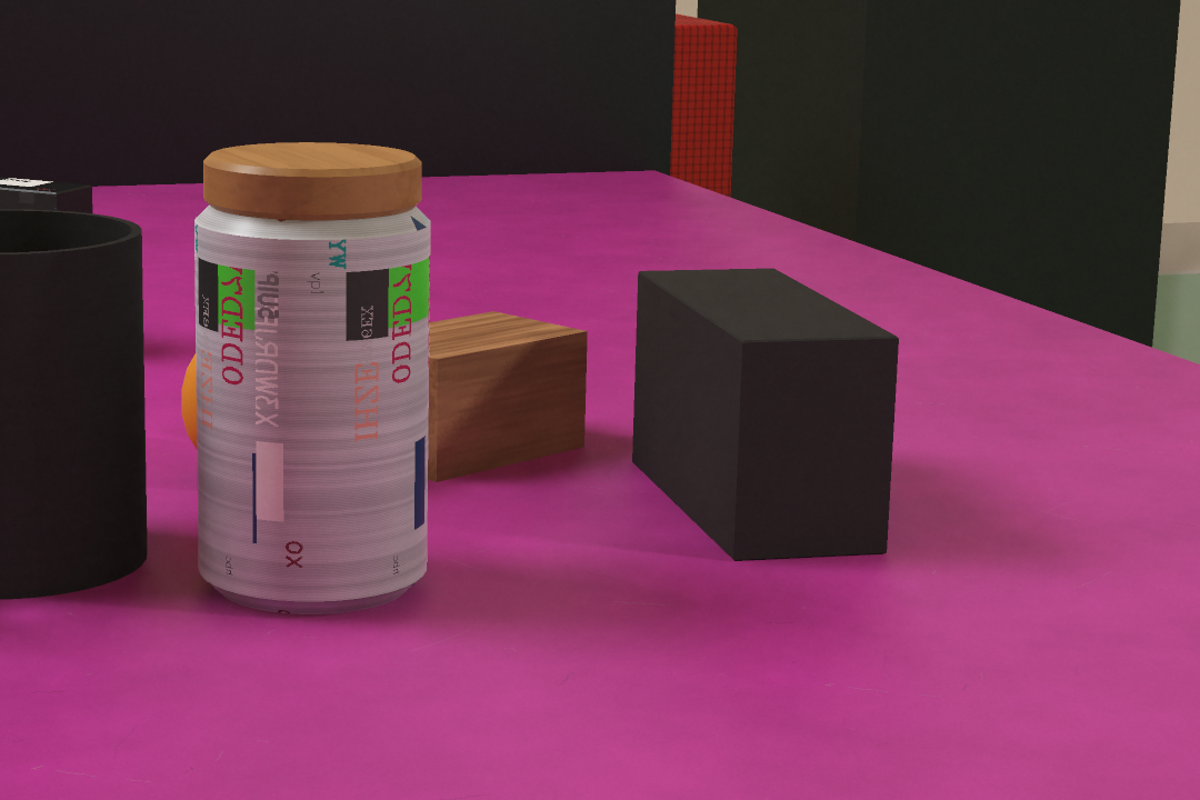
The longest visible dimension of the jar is 14.4 centimetres.
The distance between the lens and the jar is 70.2 centimetres.
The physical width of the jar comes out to 7 centimetres.
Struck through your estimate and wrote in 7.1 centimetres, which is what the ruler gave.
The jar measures 7.1 centimetres across.
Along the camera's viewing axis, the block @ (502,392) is 90.9 centimetres out.
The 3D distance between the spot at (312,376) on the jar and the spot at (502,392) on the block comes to 20.2 centimetres.
